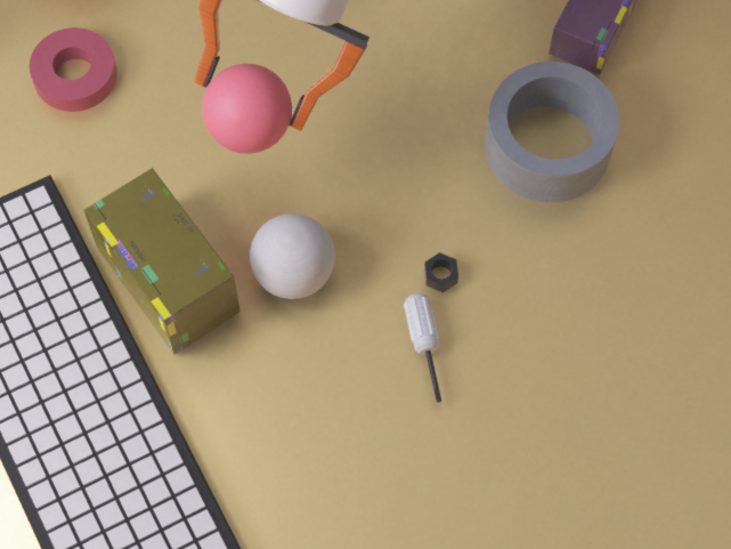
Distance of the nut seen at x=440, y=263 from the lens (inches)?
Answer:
50.4
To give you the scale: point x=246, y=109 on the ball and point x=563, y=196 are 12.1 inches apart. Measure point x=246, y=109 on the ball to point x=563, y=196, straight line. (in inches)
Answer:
12.1
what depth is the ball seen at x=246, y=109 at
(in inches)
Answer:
47.5
